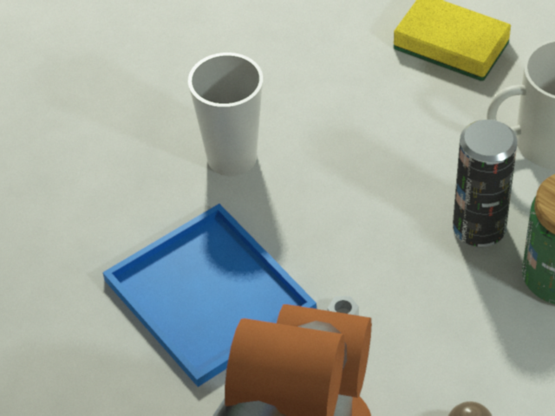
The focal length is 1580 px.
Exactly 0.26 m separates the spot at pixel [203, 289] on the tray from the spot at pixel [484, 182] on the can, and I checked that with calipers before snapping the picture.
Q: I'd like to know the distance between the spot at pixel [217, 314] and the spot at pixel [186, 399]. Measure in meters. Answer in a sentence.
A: I get 0.09 m.
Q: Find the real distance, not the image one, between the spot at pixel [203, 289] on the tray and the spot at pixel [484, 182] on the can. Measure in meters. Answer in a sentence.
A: It's 0.26 m.
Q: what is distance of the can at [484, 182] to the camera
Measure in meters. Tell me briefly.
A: 1.32 m from the camera.
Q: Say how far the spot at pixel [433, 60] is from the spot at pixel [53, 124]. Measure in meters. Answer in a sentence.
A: I get 0.37 m.
